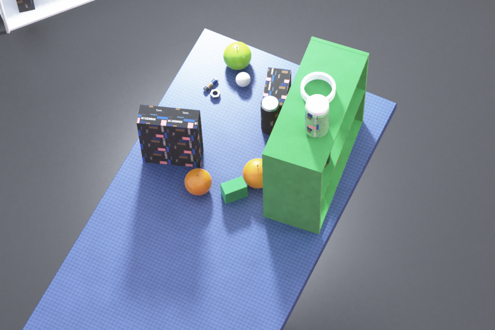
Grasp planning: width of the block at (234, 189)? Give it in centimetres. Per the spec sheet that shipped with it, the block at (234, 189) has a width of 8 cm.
8 cm
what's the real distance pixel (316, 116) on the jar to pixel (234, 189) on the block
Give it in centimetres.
Straight line: 50 cm.
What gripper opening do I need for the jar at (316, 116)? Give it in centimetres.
7 cm
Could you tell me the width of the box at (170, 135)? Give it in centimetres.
20 cm
